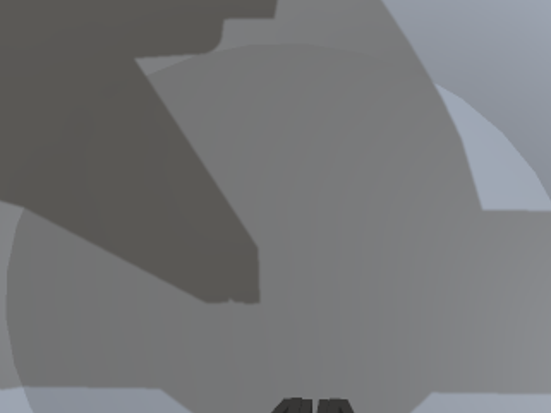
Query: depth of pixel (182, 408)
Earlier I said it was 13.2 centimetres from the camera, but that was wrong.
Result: 15.9 centimetres.
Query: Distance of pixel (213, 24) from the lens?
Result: 13.6 centimetres.
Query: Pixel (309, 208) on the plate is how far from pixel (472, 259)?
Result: 3.4 centimetres.
